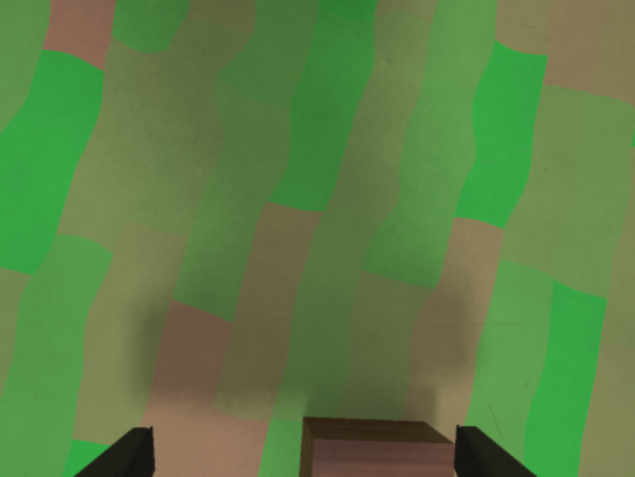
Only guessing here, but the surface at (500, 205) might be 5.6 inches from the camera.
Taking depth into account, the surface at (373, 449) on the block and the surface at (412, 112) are 4.6 inches apart.
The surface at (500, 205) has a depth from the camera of 8.3 inches.
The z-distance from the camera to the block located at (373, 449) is 6.6 inches.
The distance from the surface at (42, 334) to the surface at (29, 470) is 1.7 inches.
